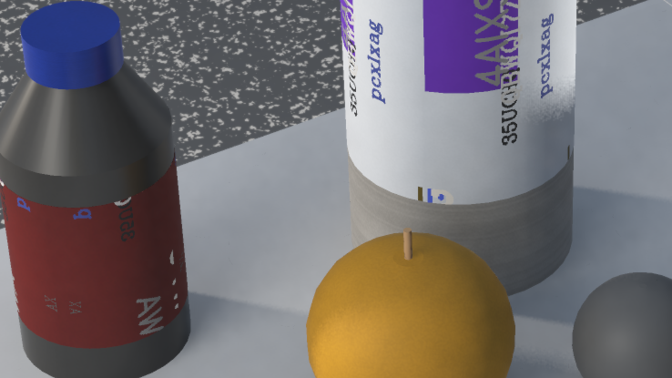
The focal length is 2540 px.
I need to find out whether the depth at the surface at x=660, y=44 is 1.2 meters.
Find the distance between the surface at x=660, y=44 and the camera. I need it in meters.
Close to 0.969 meters.
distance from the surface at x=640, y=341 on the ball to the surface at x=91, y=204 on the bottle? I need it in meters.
0.172 meters
